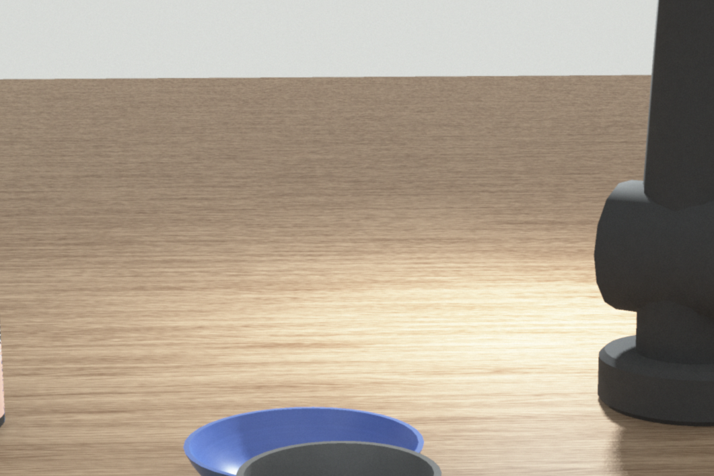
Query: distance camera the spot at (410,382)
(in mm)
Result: 973
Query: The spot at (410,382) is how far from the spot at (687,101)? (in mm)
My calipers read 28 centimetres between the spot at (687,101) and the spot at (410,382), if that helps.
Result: 280
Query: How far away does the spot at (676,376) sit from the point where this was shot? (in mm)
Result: 874
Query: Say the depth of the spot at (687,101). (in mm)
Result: 878
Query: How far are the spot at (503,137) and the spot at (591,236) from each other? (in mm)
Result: 1211
